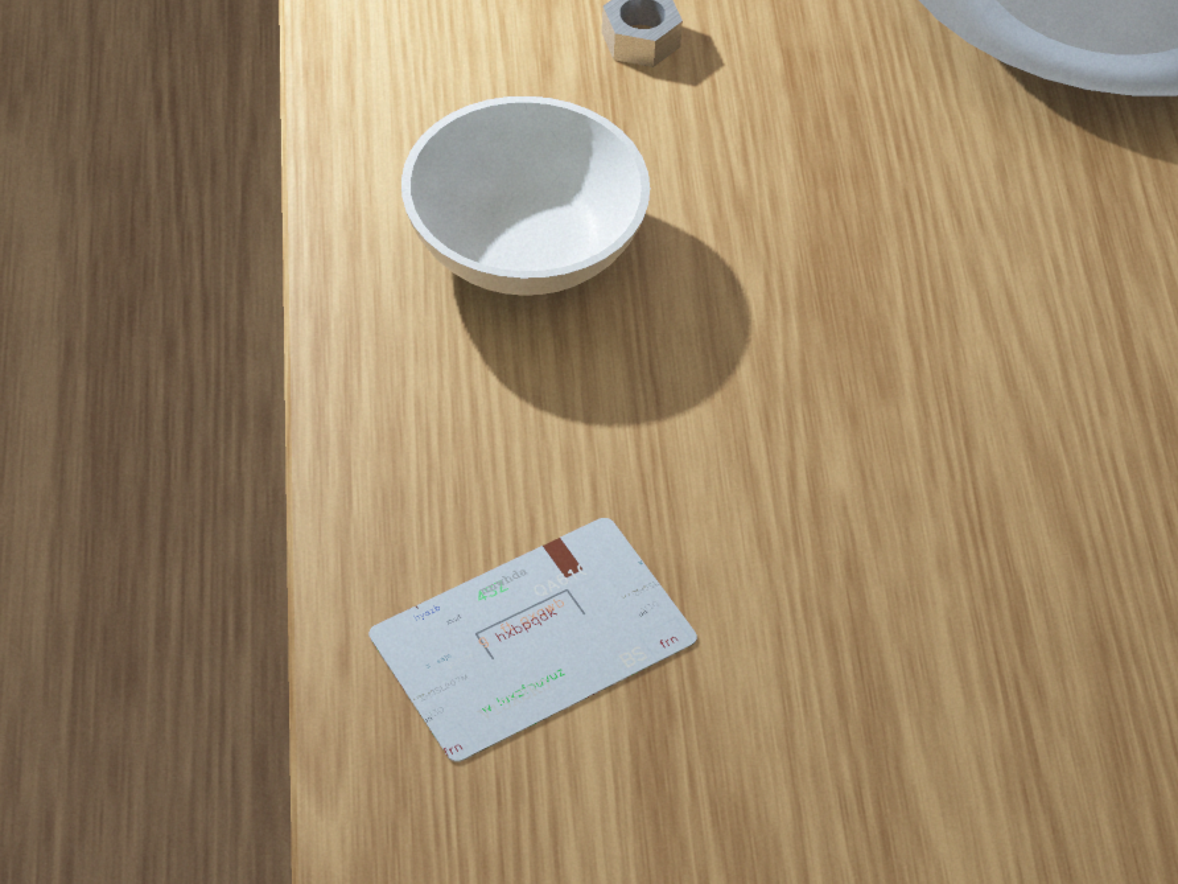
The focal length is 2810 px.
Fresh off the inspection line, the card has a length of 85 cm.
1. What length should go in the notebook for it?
Roughly 85 mm. The 85 cm figure must have the wrong number or unit.
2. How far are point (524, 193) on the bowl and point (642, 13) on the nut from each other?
~99 mm
